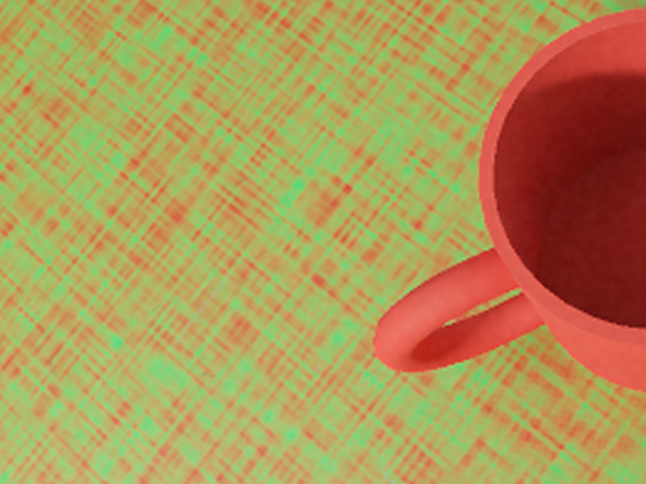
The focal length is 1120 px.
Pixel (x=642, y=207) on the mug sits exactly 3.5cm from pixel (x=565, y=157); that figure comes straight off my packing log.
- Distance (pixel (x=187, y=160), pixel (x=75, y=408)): 9.4cm
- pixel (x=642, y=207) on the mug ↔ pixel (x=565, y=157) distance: 3.5cm
